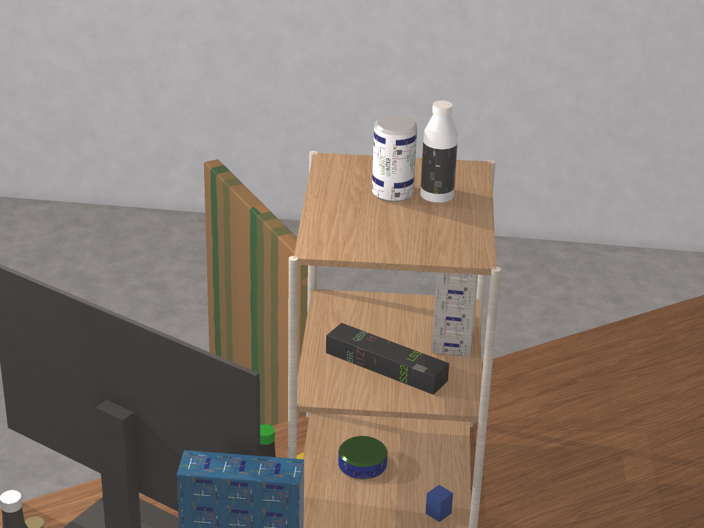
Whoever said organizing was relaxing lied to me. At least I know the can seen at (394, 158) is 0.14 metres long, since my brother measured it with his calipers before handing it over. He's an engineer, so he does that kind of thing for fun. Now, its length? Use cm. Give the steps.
Actual size = 14.0 cm (given)
Answer: 14.0 cm
